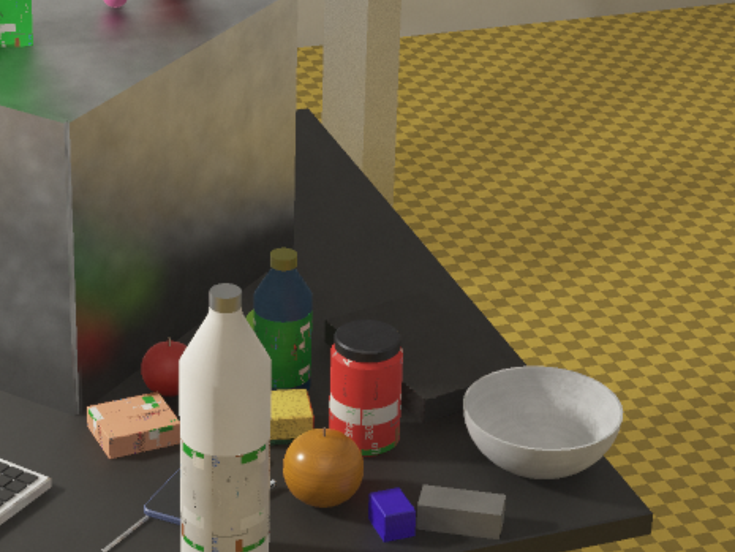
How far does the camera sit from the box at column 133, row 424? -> 245 cm
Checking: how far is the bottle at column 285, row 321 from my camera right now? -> 251 cm
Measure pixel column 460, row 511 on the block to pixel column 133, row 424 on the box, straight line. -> 38 cm
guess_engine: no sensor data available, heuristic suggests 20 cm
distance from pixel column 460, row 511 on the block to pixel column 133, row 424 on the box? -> 38 cm
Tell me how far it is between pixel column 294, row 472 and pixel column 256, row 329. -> 25 cm
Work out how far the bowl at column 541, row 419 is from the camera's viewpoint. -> 251 cm
